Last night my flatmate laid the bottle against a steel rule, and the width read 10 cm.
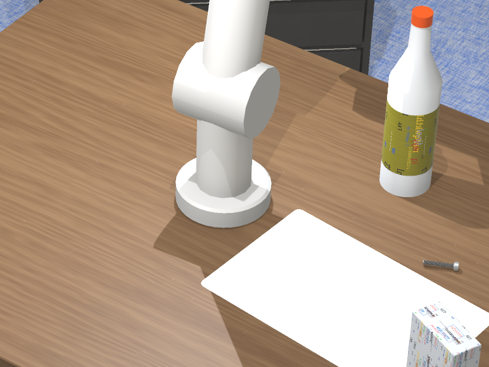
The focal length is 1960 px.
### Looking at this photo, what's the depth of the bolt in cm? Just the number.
373

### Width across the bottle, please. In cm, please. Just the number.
10

